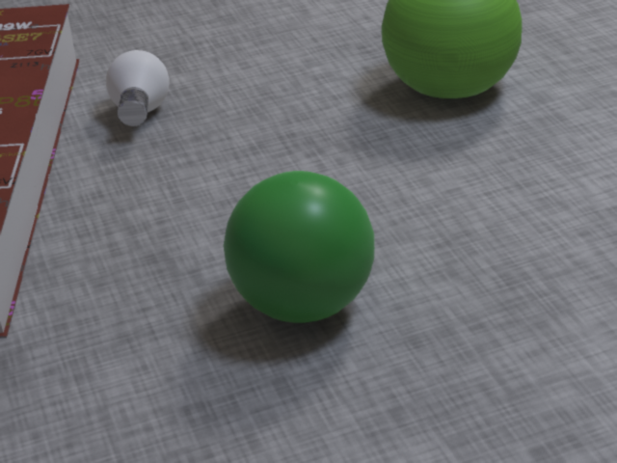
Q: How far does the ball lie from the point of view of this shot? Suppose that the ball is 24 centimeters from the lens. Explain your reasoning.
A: Depth ≈ 24.0 cm, as given
So the depth is 24.0 cm.
